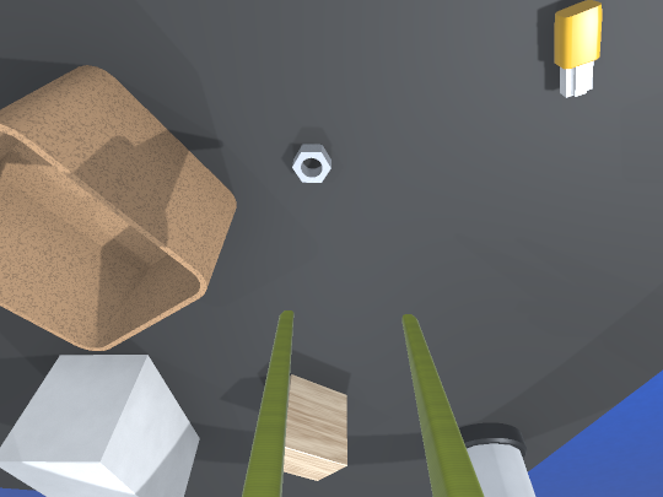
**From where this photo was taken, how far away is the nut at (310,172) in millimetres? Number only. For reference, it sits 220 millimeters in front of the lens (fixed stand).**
220

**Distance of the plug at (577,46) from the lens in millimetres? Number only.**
168

